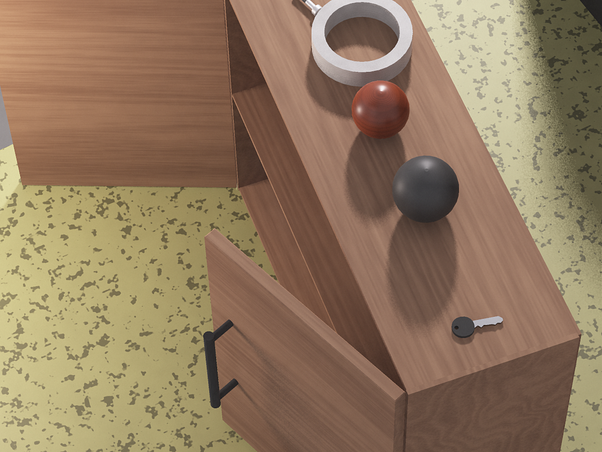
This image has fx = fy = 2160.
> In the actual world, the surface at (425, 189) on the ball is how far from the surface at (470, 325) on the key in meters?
0.13
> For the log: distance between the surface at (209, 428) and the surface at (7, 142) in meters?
1.18
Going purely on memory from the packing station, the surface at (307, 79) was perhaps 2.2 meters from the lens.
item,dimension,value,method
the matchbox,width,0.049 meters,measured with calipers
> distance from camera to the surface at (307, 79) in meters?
2.17
